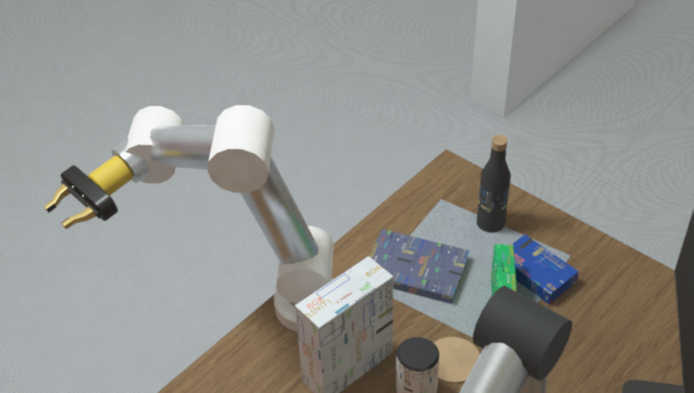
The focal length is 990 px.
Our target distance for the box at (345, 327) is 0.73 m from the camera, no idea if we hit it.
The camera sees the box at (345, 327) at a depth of 1.69 m.
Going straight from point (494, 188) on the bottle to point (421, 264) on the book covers 0.21 m.
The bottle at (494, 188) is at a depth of 1.98 m.
